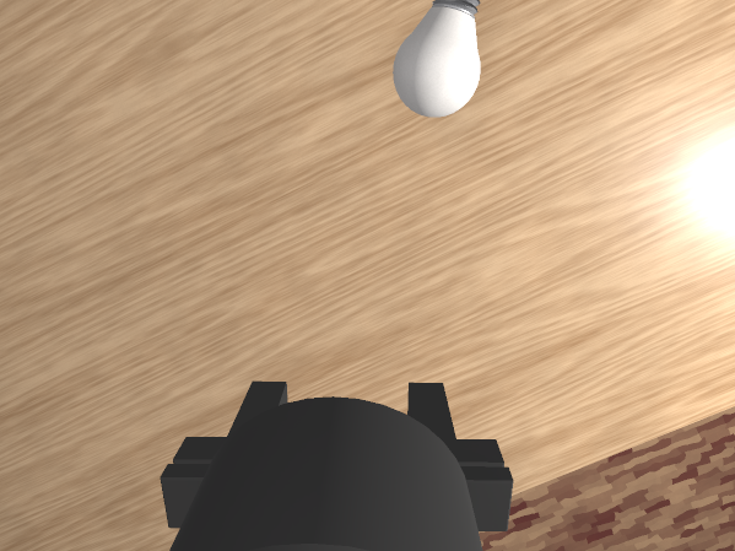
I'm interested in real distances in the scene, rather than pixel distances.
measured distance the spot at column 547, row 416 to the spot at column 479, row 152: 20.6 cm.
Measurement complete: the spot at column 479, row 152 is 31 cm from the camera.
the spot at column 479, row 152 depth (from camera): 31 cm.
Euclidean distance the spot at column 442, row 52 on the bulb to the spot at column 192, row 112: 15.8 cm.
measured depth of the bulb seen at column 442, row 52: 24.9 cm.
